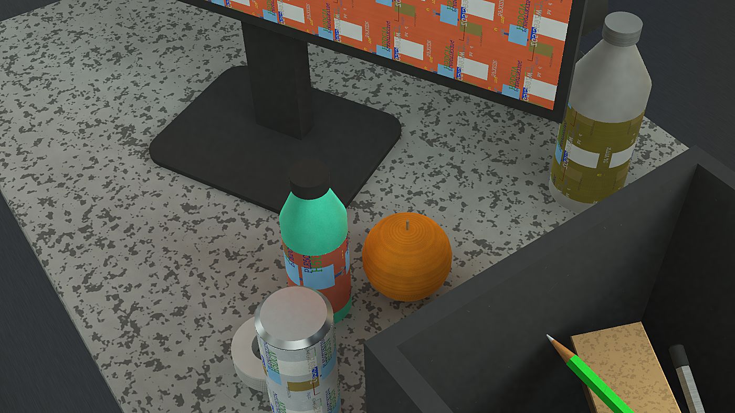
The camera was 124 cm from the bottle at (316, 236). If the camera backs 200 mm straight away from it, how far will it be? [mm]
1440 mm
